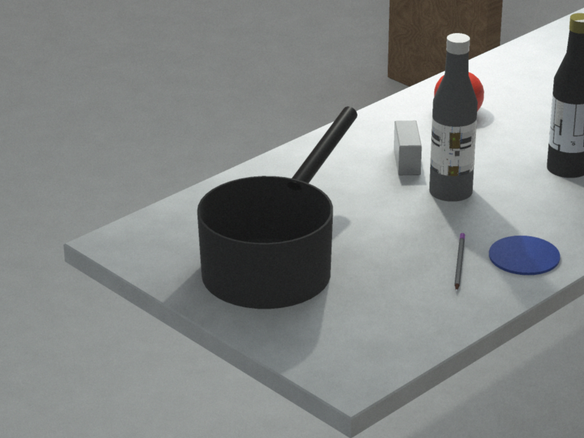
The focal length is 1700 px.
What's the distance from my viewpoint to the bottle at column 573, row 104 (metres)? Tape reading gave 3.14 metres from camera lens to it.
That's 3.14 metres.
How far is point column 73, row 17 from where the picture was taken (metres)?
It's 6.13 metres away.
